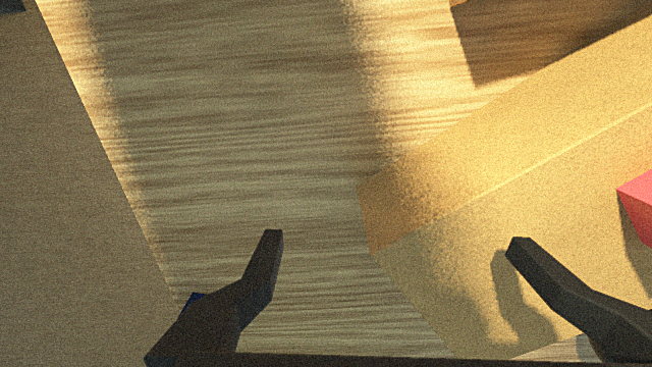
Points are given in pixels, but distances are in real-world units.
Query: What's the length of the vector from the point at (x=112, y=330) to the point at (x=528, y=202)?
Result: 2162 millimeters
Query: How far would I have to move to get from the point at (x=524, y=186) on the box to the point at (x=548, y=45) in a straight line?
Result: 105 millimeters
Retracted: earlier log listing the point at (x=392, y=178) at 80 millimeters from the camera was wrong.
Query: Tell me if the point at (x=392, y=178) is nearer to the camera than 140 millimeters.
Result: No
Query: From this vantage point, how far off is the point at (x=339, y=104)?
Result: 170 millimeters
